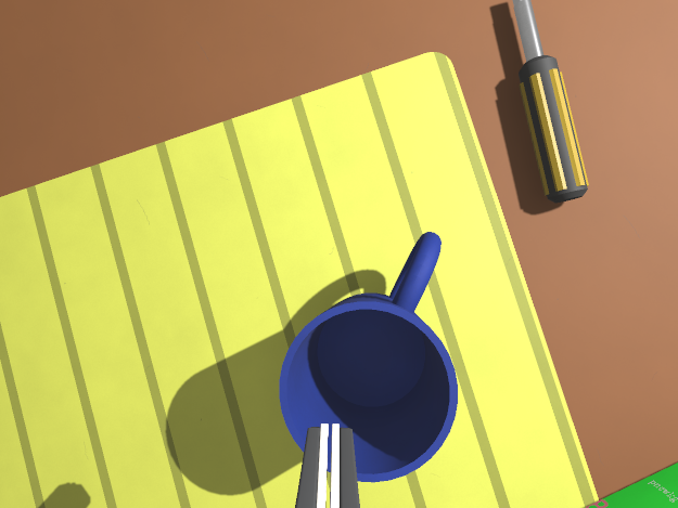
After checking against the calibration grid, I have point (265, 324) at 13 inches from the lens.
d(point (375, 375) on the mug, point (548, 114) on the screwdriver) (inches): 9
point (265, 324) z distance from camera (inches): 13
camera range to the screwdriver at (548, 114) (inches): 12
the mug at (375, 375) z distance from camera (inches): 12
